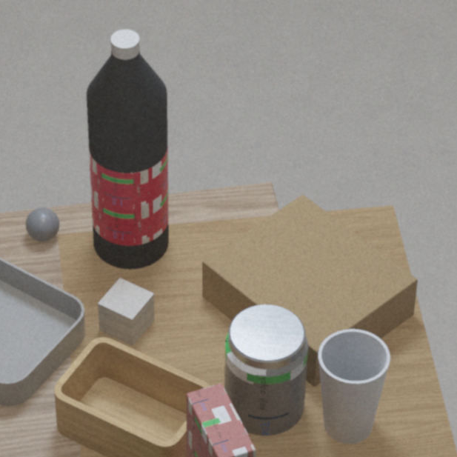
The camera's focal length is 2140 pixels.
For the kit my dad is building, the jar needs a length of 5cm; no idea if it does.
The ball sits 246cm from the camera.
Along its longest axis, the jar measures 14cm.
